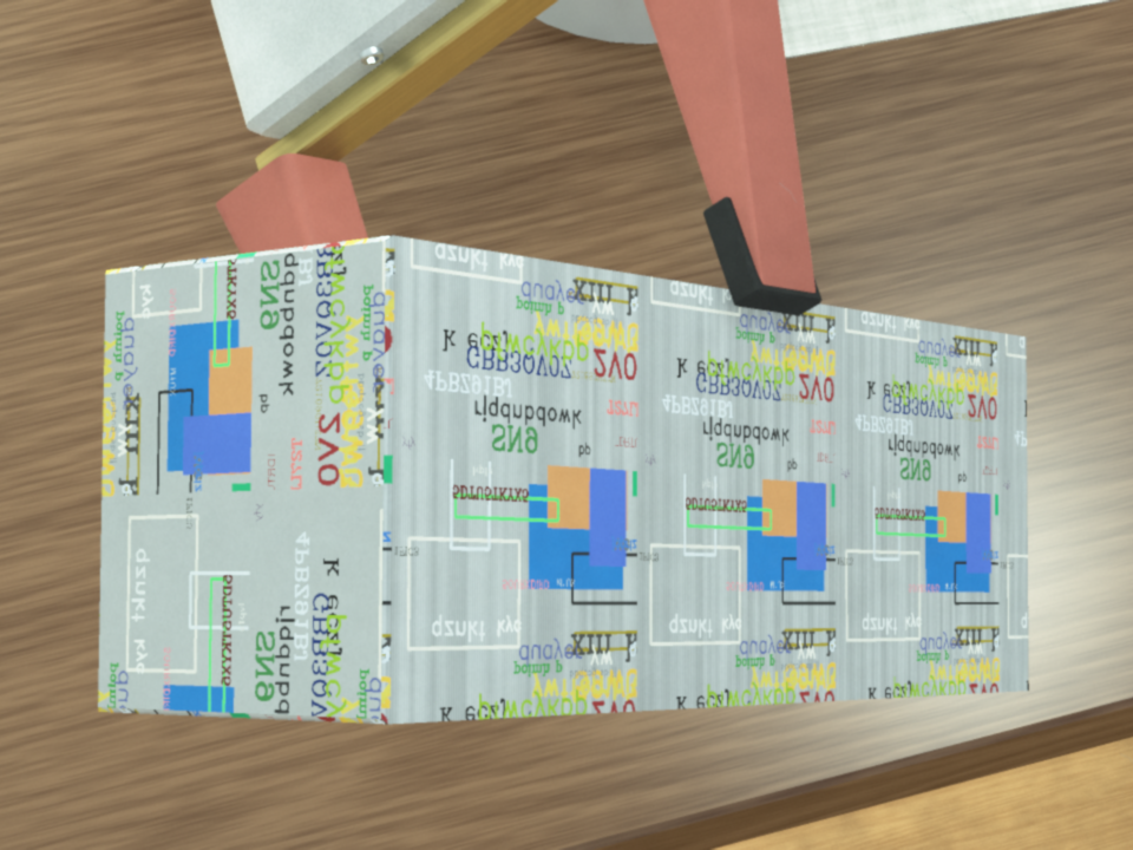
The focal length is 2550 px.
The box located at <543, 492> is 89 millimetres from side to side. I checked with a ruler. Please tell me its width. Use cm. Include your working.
Physical size = 8.9 cm, as given
Answer: 8.9 cm
